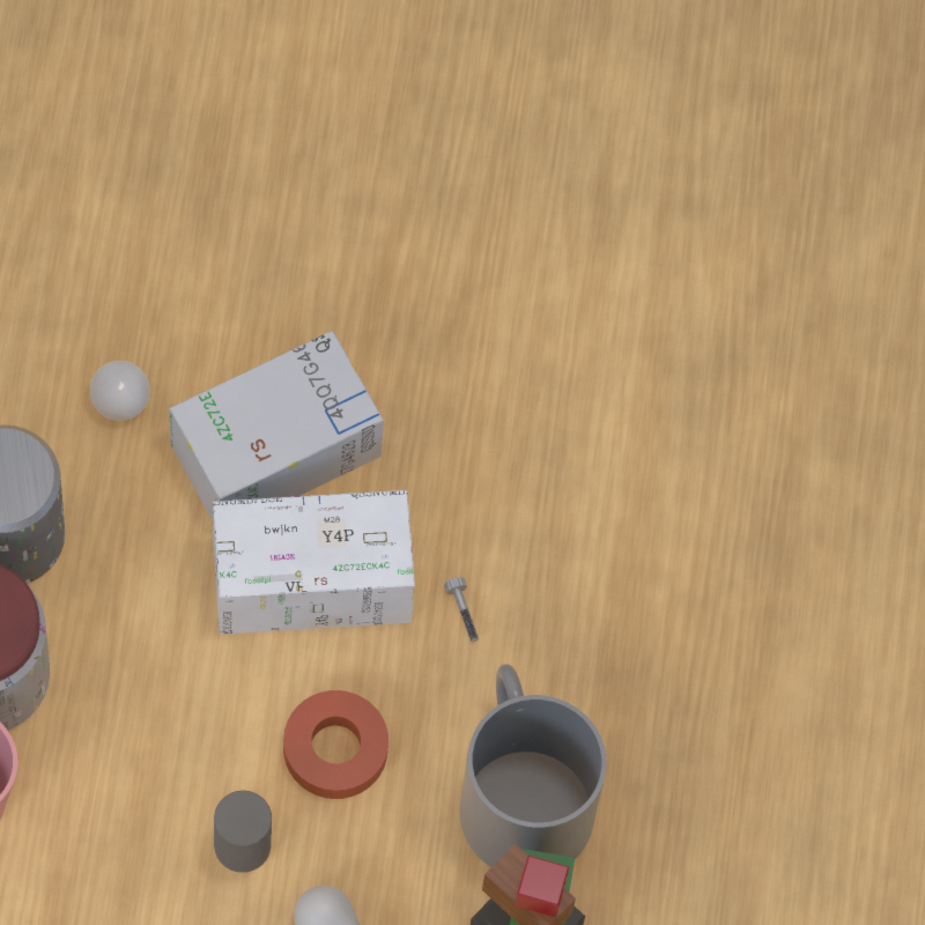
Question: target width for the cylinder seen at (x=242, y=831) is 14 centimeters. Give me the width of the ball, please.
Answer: 4 centimeters

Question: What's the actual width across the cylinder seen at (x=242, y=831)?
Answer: 4 centimeters

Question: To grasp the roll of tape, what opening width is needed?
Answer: 7 centimeters

